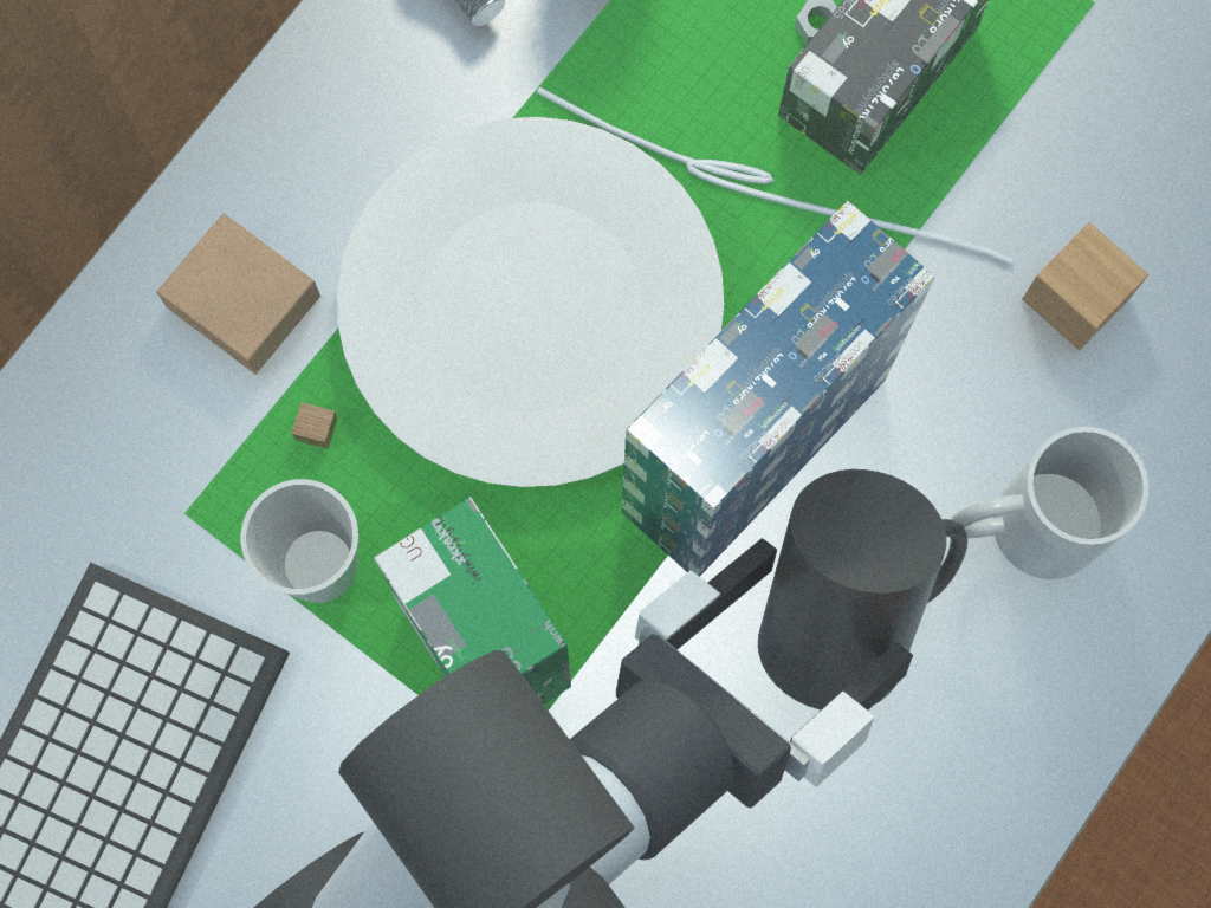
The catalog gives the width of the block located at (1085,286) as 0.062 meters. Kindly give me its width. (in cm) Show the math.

True size = 6.2 cm (your figure)
No estimate is needed, so the answer is 6.2 cm.
